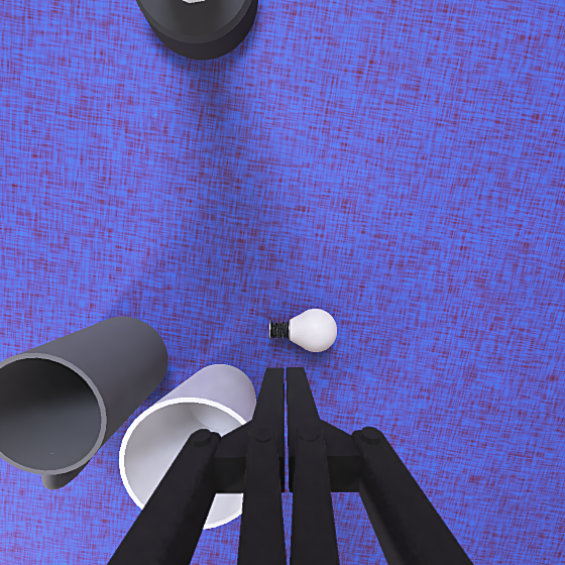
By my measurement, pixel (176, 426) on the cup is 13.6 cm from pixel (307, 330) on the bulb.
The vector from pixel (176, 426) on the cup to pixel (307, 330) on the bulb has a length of 13.6 cm.
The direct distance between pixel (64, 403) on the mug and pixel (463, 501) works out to 36.8 cm.
